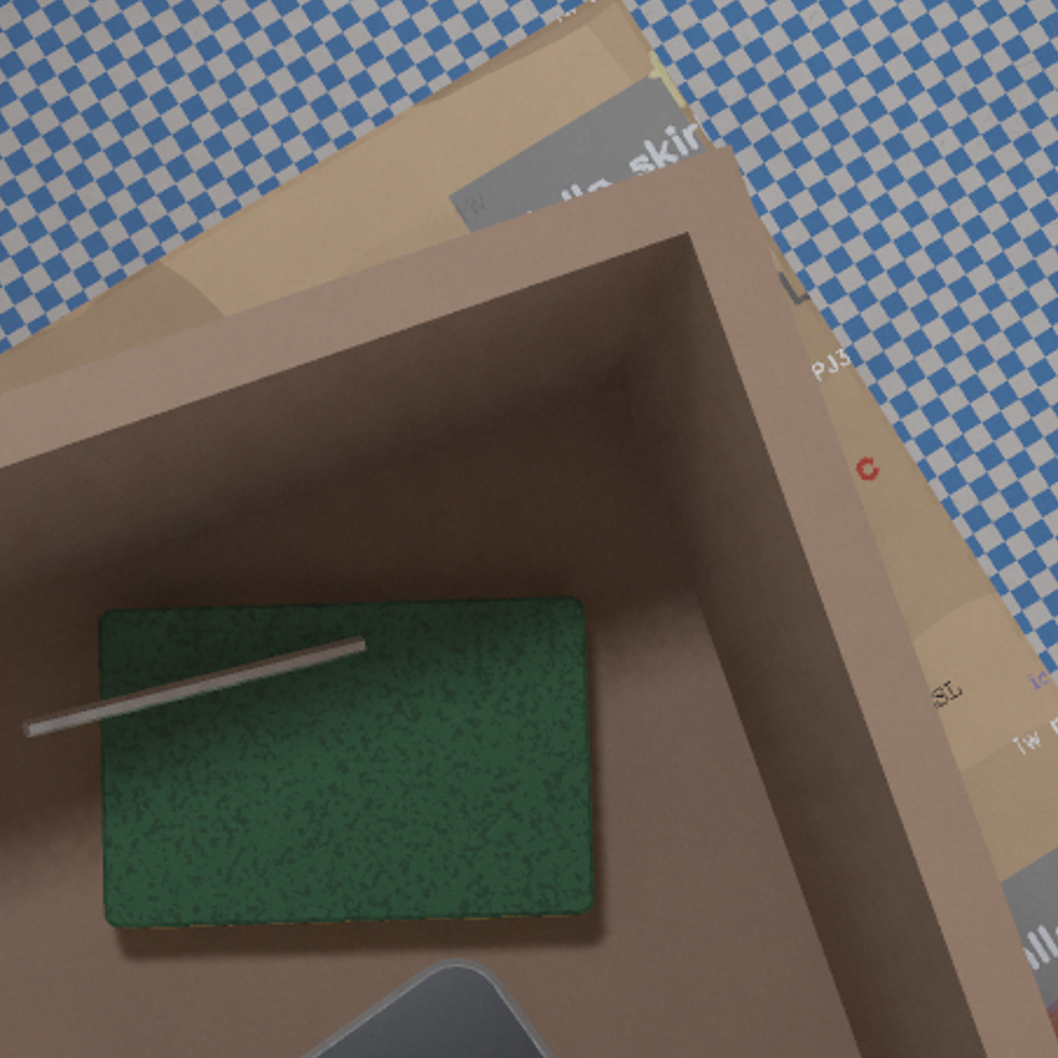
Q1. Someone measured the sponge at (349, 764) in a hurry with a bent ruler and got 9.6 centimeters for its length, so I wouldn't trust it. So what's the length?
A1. around 11 centimeters

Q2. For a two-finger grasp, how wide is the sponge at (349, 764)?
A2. around 7.2 centimeters

